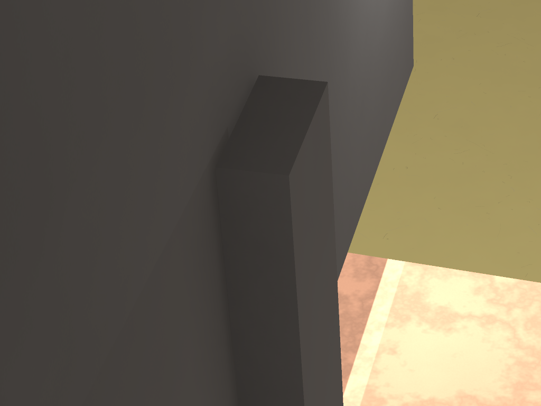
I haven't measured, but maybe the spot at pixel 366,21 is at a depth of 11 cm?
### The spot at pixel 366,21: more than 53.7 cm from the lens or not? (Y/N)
Y

